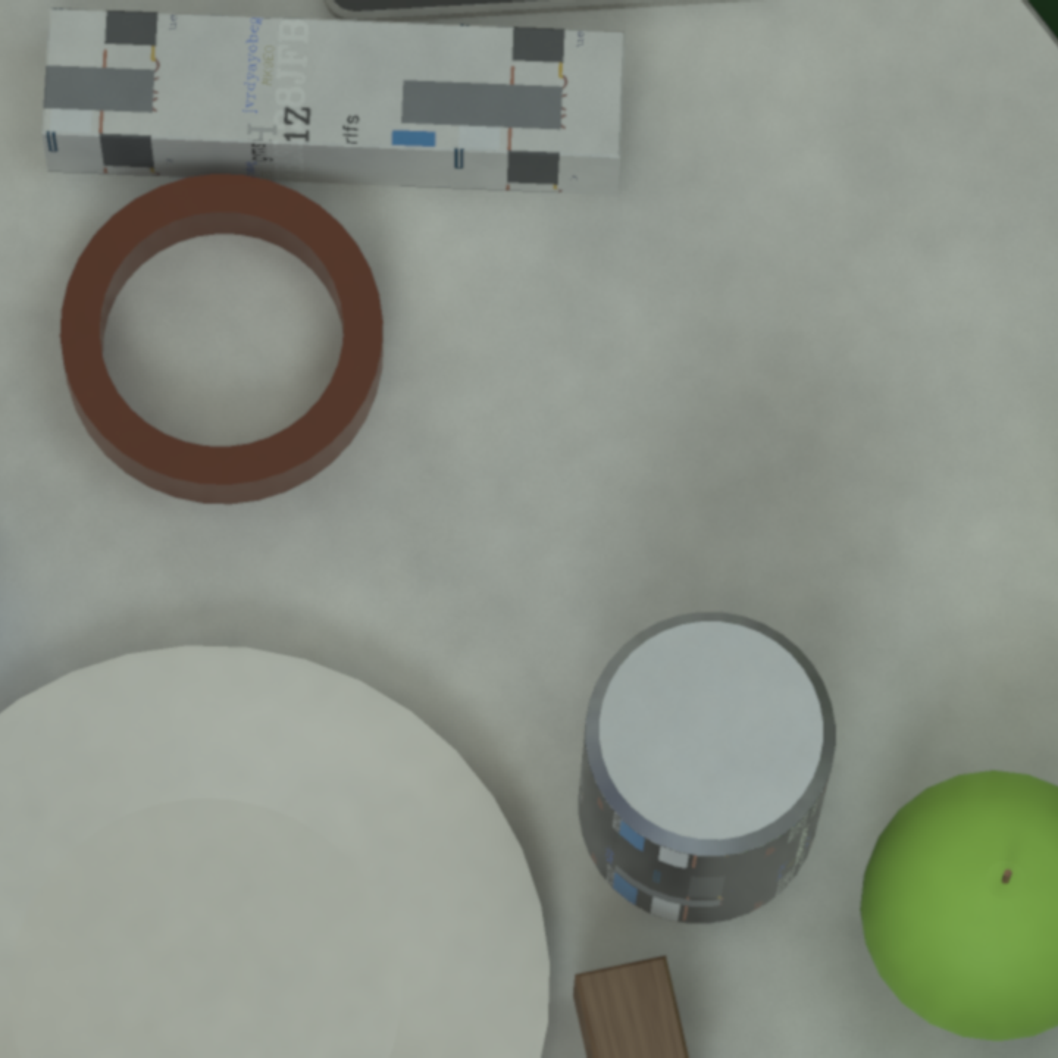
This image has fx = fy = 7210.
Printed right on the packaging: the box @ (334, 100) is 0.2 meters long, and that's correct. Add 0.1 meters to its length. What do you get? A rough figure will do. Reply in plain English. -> That comes to 0.3 meters.
